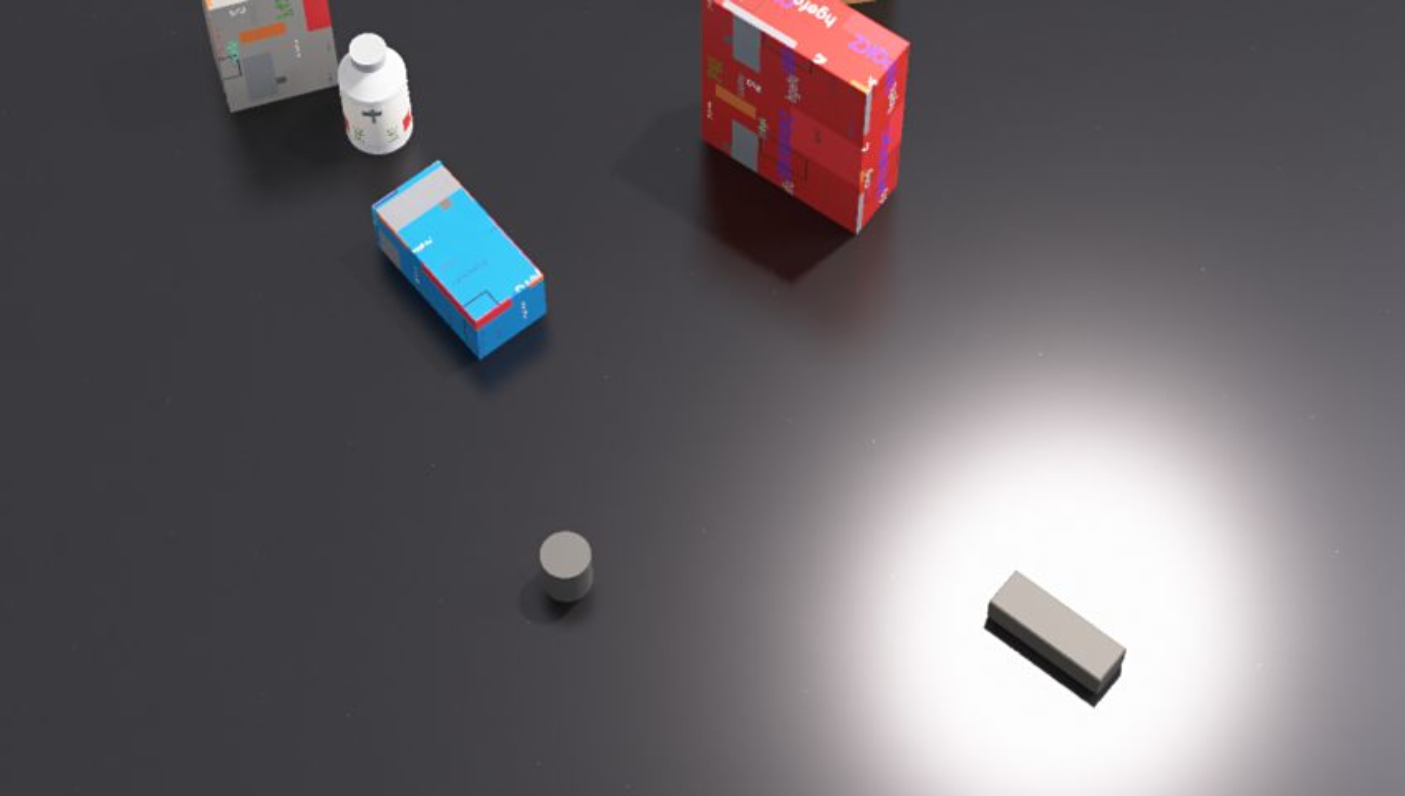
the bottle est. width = 0.05 metres.
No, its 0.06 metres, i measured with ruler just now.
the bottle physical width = 0.06 metres.
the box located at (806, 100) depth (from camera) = 3.22 metres.
